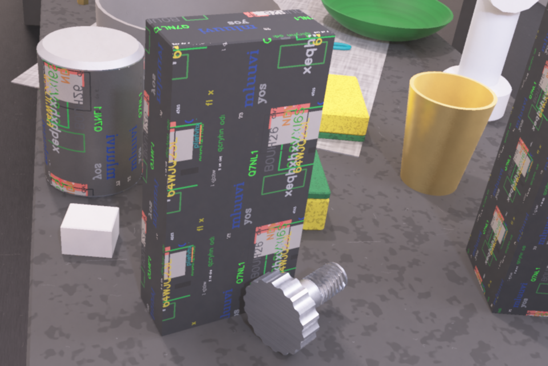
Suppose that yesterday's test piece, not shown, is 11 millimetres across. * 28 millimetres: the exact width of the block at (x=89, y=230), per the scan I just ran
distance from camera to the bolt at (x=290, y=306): 284 millimetres
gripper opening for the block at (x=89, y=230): 28 millimetres
